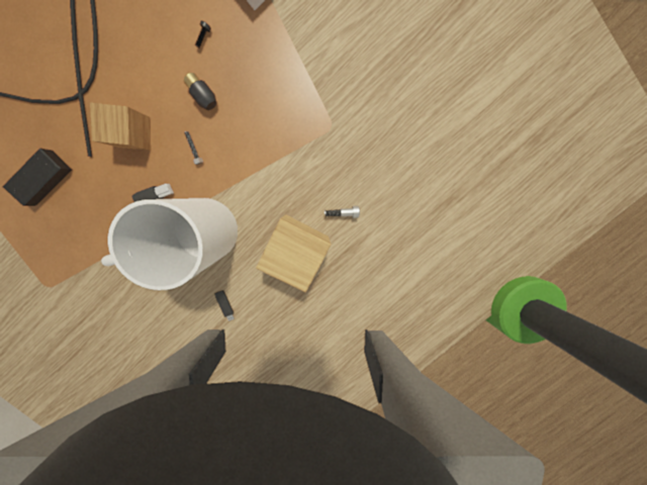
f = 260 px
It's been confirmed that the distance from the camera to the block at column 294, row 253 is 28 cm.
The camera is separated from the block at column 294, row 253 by 28 cm.
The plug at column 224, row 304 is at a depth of 34.6 cm.
